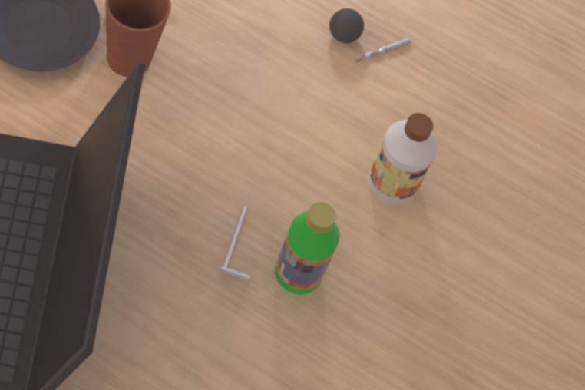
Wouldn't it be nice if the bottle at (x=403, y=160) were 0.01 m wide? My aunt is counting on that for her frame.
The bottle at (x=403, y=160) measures 0.06 m across.
